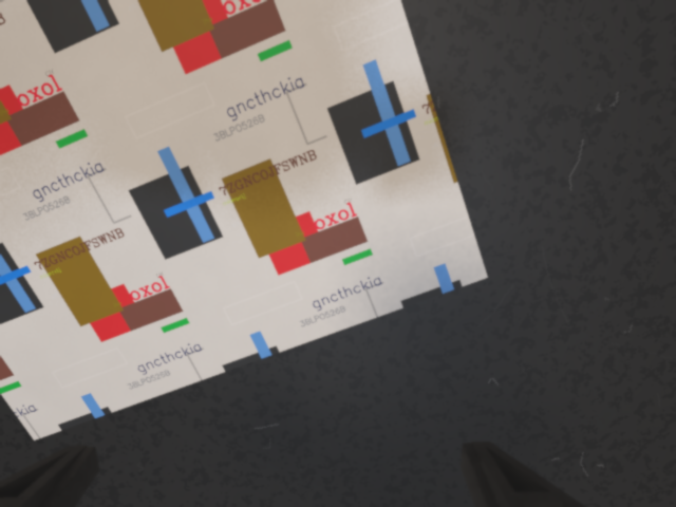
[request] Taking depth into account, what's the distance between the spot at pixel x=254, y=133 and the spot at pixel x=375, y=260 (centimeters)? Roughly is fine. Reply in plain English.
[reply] Close to 7 cm.
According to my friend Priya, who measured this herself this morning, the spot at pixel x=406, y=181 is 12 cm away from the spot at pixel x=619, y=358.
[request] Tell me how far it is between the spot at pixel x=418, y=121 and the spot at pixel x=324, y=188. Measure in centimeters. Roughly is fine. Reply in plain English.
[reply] It comes to 4 cm.
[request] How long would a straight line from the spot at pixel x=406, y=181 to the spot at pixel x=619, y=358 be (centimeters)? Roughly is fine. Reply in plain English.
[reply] 12 cm
